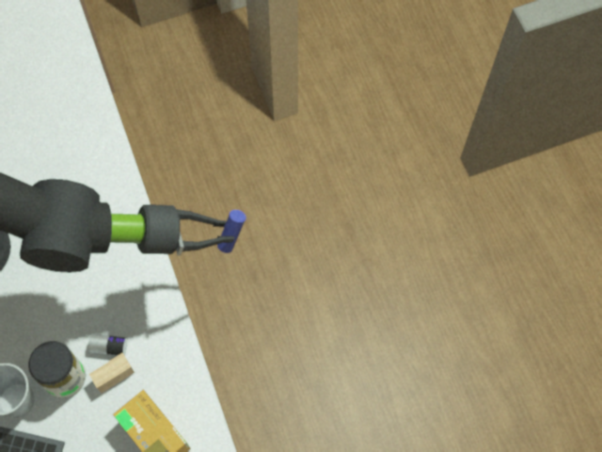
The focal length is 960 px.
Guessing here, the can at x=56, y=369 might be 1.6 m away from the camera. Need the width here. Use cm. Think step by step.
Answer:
Depth ≈ 157.6 cm
Edges: (41, 385), (73, 353)
Size in the image = sqrt((73 - 41)^2 + (385 - 353)^2) = 45 px
Physical size = depth * size in the image / focal length = 157.6 * 45 / 960 = 7.4 cm
